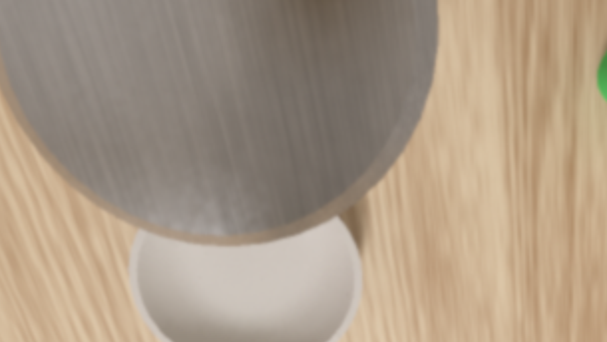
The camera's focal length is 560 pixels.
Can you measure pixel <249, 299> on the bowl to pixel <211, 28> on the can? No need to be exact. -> That's roughly 17 cm.
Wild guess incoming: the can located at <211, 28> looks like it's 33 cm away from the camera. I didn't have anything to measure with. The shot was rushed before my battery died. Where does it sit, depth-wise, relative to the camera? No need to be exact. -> Close to 8 cm.
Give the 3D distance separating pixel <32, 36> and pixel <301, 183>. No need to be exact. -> Straight line: 4 cm.
